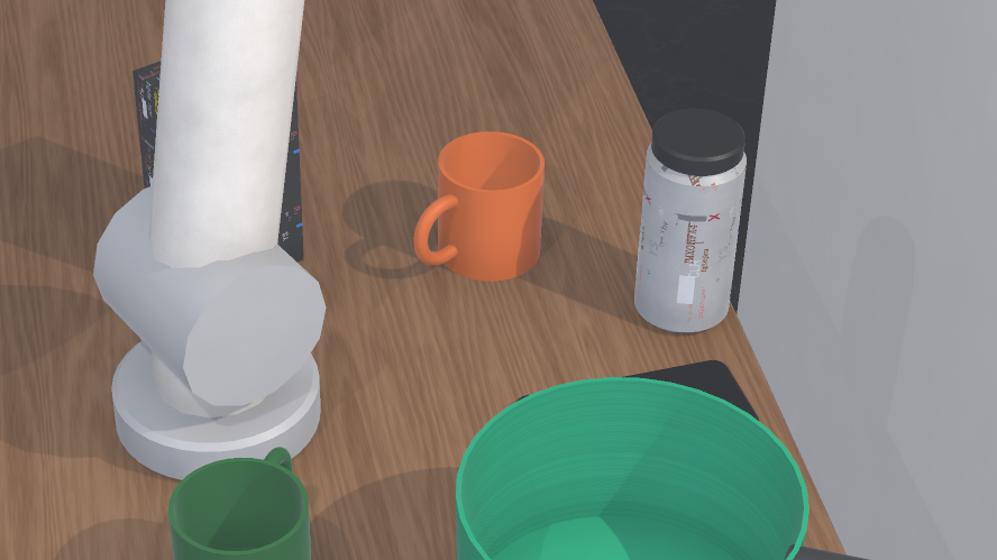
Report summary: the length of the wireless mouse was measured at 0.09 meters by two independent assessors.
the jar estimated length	0.16 meters
